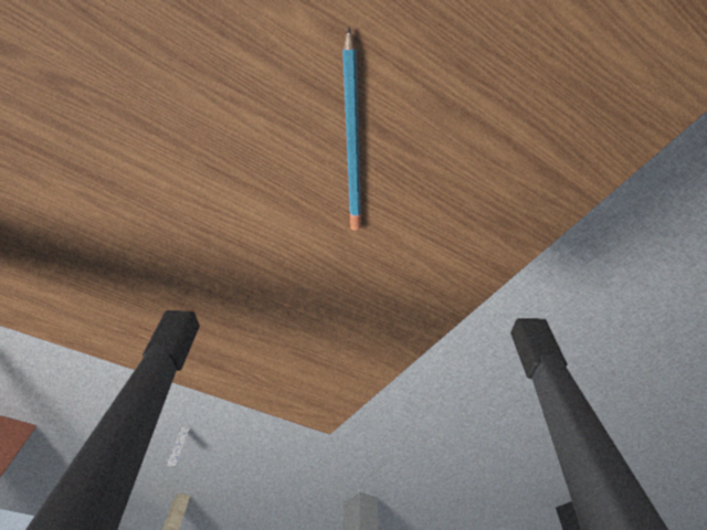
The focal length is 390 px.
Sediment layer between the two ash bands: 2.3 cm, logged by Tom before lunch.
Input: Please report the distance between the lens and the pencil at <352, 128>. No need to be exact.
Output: 24 cm
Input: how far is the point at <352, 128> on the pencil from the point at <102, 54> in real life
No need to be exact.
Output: 15 cm
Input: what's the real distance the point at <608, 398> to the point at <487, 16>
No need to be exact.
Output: 219 cm
